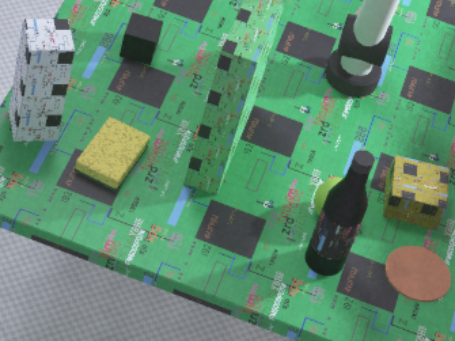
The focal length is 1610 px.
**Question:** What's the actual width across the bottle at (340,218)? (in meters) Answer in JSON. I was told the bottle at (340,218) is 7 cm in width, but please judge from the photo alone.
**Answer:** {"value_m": 0.06}

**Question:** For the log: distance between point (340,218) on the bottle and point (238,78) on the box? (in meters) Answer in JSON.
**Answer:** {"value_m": 0.25}

